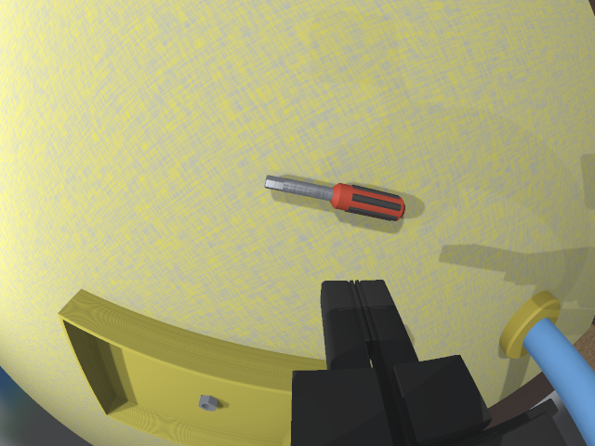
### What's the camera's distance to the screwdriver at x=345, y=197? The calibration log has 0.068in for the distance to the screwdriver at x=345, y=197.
About 5.5in, going by the photo. Is 0.068in a typo?

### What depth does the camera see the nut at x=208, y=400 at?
Approximately 8.8in

